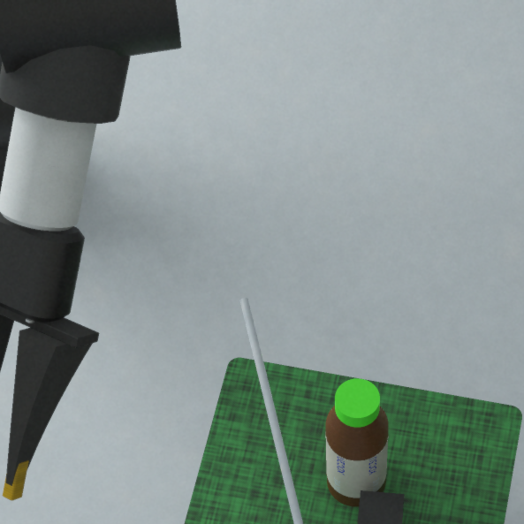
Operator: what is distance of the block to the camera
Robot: 1.24 m
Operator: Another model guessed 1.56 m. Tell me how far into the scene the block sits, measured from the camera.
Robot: 1.24 m
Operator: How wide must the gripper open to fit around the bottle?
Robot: 0.04 m
